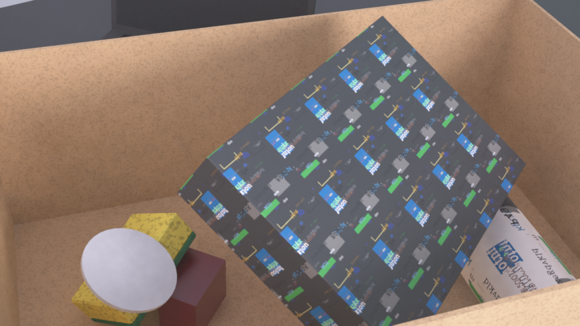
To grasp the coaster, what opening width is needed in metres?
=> Approx. 0.085 m
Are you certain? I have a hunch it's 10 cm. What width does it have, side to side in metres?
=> Approx. 0.085 m
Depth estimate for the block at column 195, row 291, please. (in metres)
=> Approx. 0.684 m
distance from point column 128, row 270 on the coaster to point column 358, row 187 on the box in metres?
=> Approx. 0.217 m
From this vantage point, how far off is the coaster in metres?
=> Approx. 0.637 m
